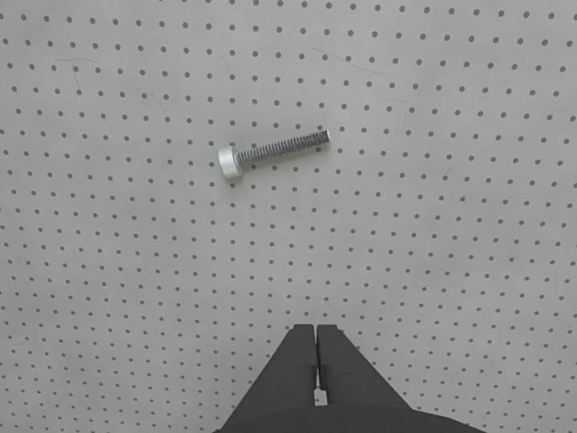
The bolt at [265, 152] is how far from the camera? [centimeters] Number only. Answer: 20.9
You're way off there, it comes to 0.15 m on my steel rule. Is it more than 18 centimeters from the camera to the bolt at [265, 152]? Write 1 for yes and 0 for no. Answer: 0
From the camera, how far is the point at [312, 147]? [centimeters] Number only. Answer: 14.9
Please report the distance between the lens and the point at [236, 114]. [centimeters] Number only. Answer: 15.3
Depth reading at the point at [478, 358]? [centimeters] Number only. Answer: 18.7
